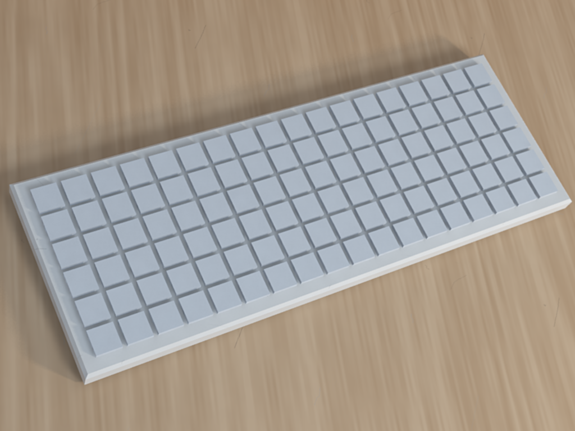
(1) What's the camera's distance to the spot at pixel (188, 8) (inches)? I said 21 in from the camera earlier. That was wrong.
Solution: 27.4 in
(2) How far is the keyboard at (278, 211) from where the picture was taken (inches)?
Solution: 24.5 in
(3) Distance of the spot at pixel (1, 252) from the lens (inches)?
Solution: 22.9 in
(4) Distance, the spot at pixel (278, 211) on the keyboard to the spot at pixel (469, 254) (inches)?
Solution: 5.4 in
